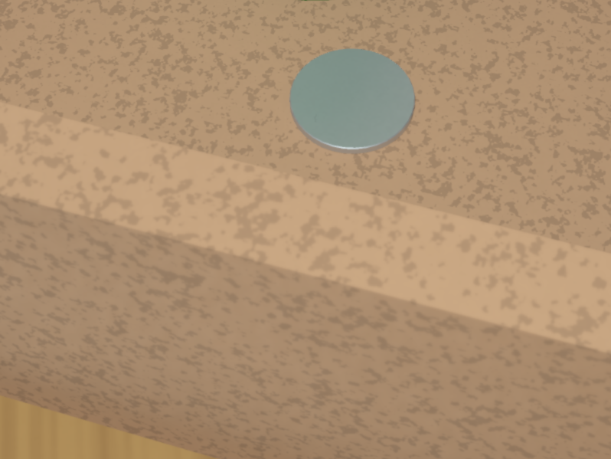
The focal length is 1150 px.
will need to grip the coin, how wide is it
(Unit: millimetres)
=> Around 25 mm.
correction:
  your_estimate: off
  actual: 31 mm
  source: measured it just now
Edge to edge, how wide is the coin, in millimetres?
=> 31 mm.
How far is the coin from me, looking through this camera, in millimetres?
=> Around 285 mm.
